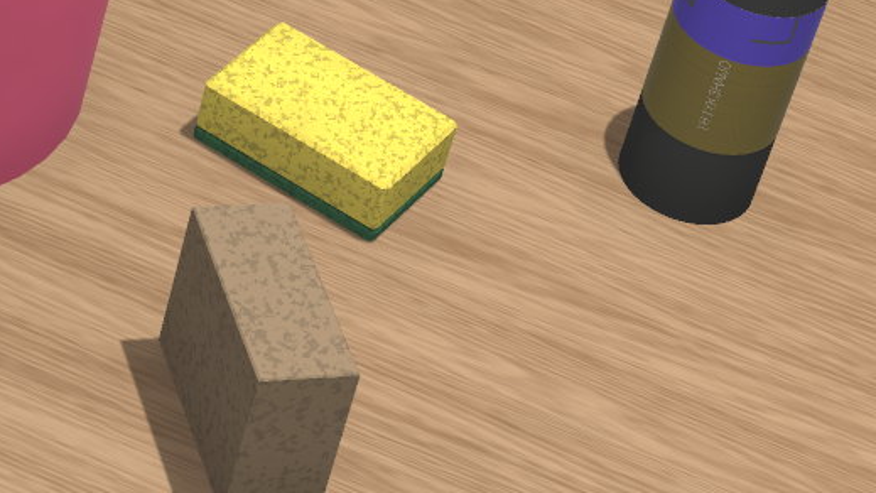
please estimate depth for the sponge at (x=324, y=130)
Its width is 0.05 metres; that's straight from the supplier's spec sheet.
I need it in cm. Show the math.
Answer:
True span = 5.0 cm (given)
Edges: (287, 191), (360, 67)
Apparent span = sqrt((360 - 287)^2 + (191 - 67)^2) = 144 px
Focal length ≈ 3640 px
Depth = focal length * true span / apparent span = 3640 * 5.0 / 144 = 126.4 cm
